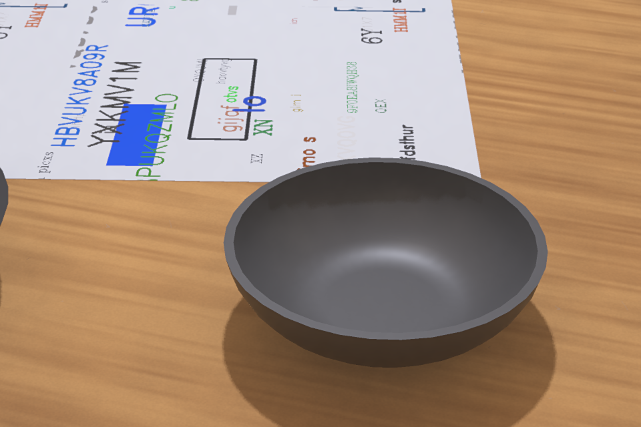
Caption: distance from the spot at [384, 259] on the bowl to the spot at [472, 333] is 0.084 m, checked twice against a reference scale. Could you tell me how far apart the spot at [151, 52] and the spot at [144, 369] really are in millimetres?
246

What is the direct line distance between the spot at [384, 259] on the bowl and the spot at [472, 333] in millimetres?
84

